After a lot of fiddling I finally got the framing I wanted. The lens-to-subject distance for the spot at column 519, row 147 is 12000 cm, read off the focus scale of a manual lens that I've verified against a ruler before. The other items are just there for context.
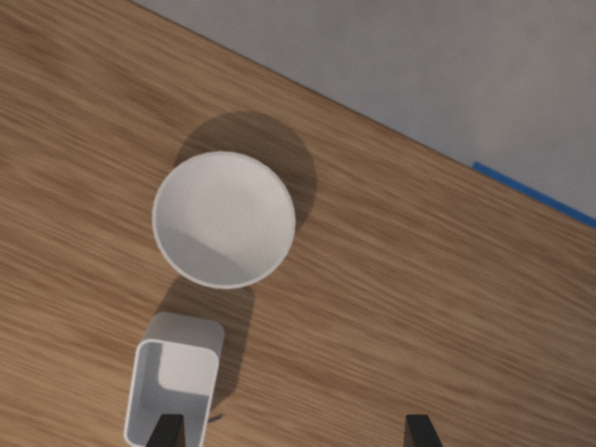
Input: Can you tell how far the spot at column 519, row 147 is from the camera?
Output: I think there's been a mix-up: it looks like 135.8 cm, not 12000 cm.
